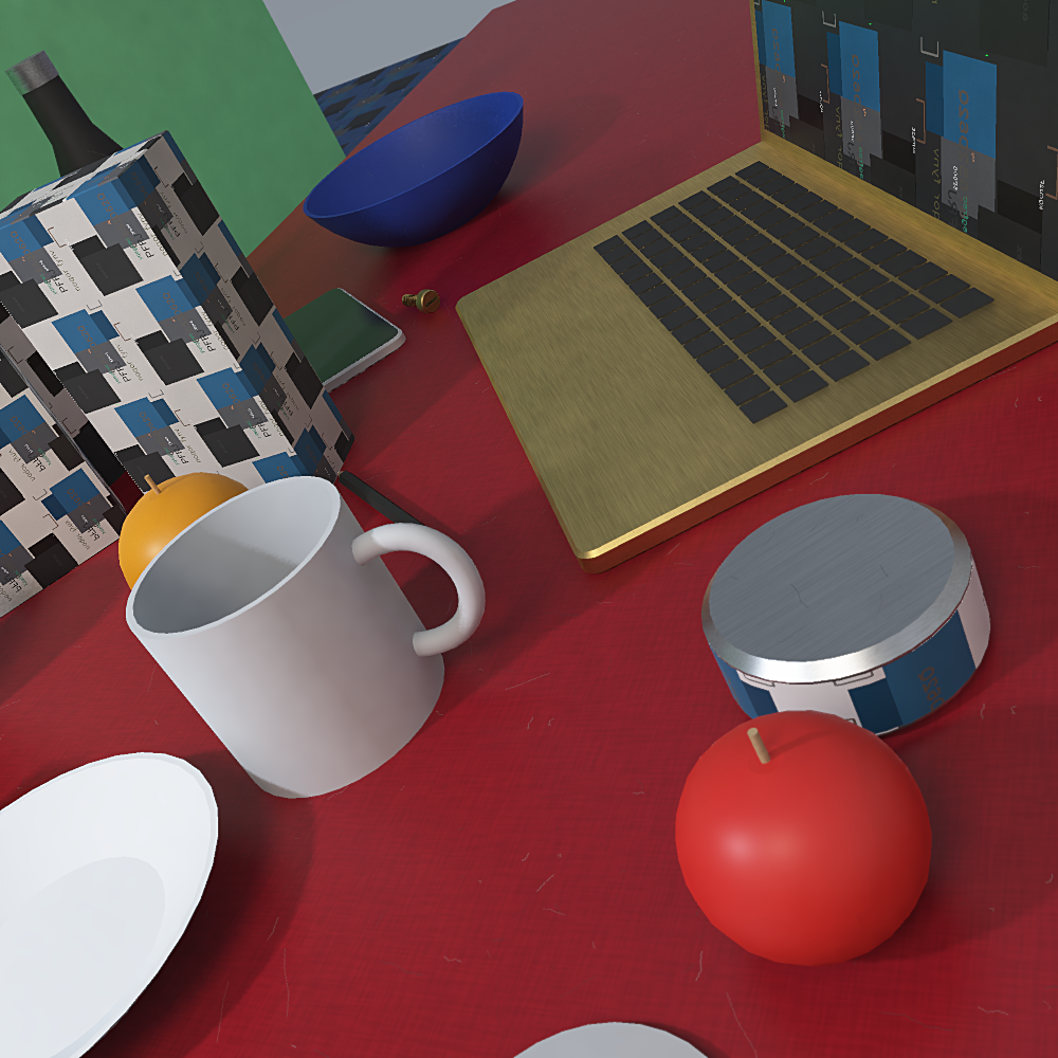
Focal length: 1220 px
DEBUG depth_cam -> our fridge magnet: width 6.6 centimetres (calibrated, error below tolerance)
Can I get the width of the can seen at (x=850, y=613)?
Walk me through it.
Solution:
Distance ≈ 36.7 cm
Endpoints: (717, 662), (977, 575)
Size in the image = √((977 − 717)² + (662 − 575)²) = 274 px
Actual size = distance × size in the image / focal length = 36.7 × 274 / 1220 = 8.2 cm
